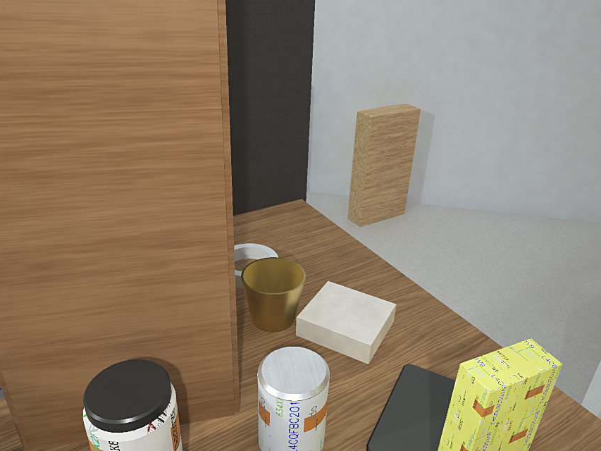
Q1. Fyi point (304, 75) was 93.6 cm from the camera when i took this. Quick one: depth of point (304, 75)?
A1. 93.6 cm

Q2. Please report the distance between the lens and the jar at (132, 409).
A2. 40.6 cm

